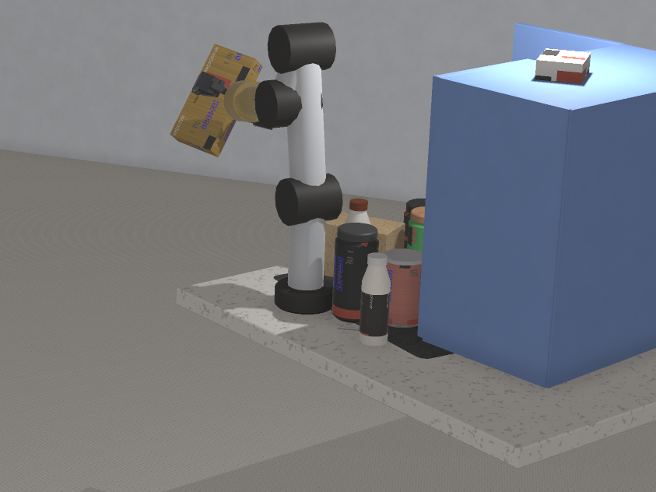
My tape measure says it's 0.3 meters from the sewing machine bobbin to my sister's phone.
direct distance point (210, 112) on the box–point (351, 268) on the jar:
0.4 meters
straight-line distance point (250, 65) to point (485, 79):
0.6 meters
